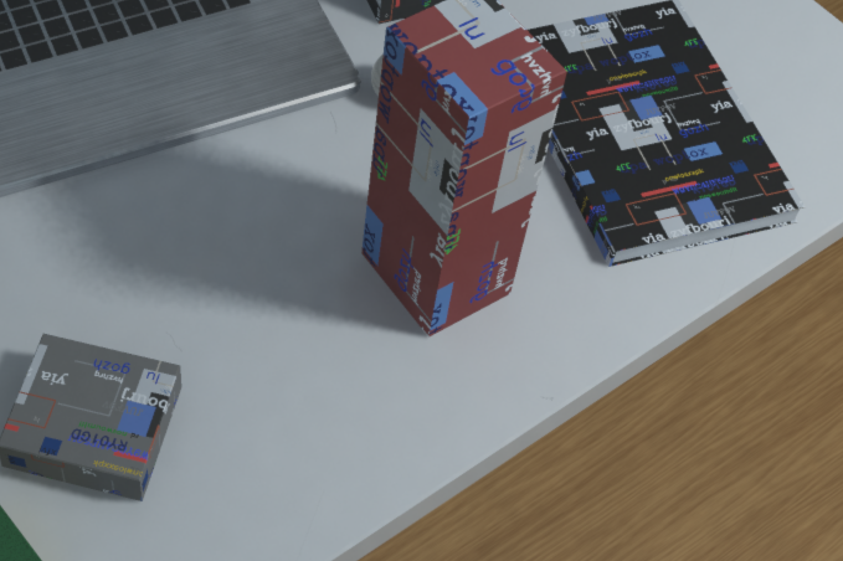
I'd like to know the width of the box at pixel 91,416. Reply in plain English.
Measured across, the box at pixel 91,416 comes to 3.7 inches.
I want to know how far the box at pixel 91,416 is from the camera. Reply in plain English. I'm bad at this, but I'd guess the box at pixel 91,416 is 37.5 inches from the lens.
Relative to the camera, the box at pixel 91,416 sits at a depth of 36 inches.
